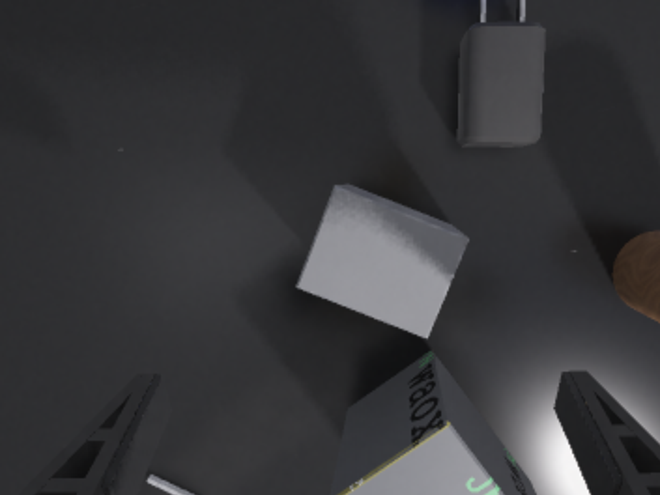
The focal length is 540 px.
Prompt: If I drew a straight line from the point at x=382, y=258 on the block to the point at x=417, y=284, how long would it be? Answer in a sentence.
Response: My estimate is 1.3 centimetres.

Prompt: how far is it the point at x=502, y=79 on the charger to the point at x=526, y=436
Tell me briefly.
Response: approx 13.5 centimetres

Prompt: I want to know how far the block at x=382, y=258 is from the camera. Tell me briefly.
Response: 15.3 centimetres.

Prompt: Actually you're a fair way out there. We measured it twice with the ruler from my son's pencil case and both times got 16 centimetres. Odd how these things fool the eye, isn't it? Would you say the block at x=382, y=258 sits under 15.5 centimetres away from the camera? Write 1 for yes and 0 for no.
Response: 0

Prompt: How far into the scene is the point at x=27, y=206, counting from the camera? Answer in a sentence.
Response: That's 22.8 centimetres.

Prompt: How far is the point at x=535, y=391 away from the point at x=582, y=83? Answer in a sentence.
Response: I get 12.1 centimetres.

